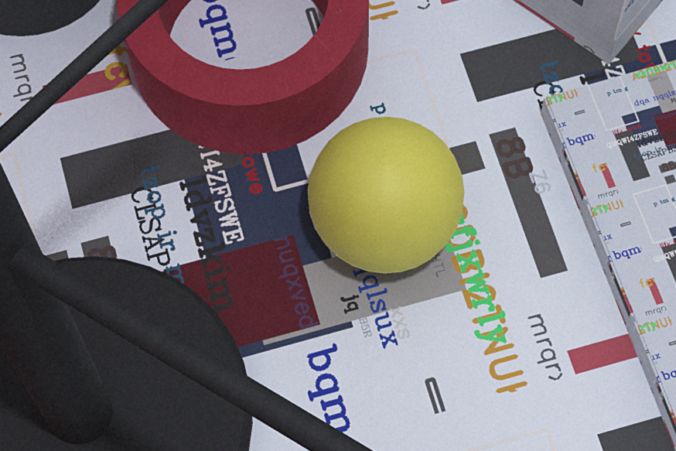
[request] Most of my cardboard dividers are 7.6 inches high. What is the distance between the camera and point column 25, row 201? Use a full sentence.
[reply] Along the camera's viewing axis, point column 25, row 201 is 29.4 inches out.
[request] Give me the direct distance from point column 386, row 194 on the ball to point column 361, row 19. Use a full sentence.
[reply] Going straight from point column 386, row 194 on the ball to point column 361, row 19 covers 3.7 inches.
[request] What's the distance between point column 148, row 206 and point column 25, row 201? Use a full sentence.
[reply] A string stretched from point column 148, row 206 to point column 25, row 201 would measure 2.2 inches.
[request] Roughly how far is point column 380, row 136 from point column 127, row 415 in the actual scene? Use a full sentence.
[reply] The Euclidean distance from point column 380, row 136 to point column 127, row 415 measures 6.2 inches.
